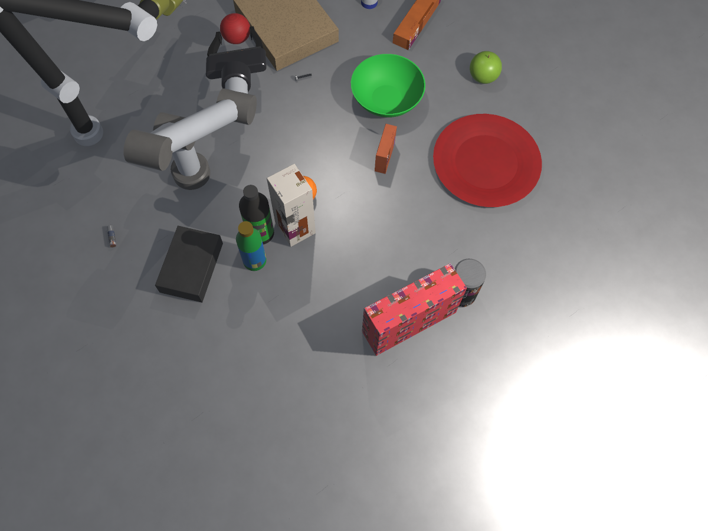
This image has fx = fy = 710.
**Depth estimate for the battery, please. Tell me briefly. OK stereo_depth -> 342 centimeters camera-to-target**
According to the information above, 342 centimeters.

